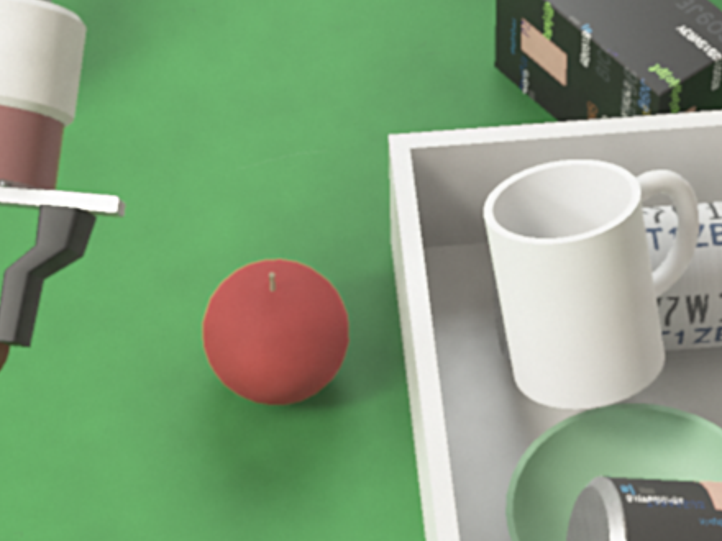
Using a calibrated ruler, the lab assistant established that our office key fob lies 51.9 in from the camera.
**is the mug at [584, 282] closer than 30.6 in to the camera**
No.

